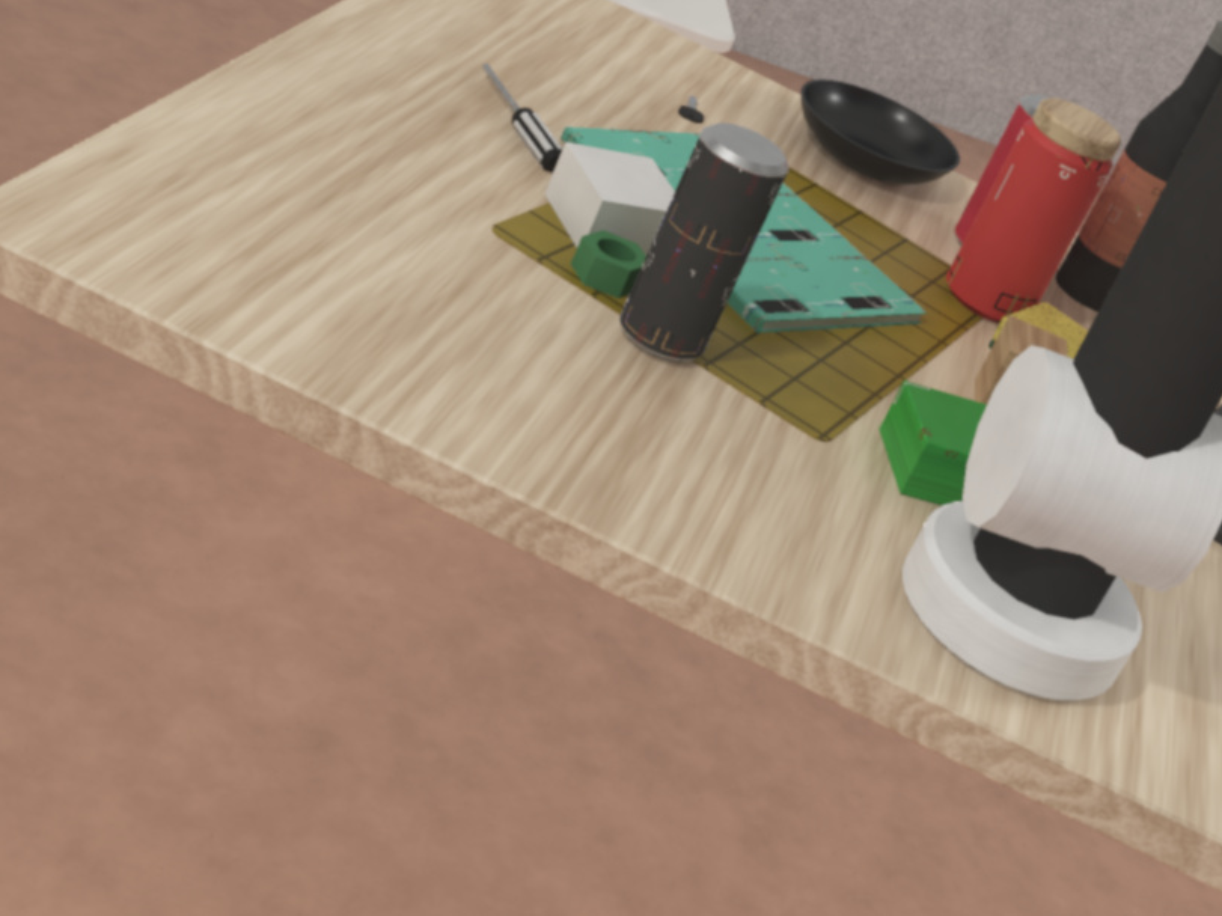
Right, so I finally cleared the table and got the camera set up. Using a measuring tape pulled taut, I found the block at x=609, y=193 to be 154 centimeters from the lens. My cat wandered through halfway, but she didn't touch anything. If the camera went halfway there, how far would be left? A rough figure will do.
77 centimeters
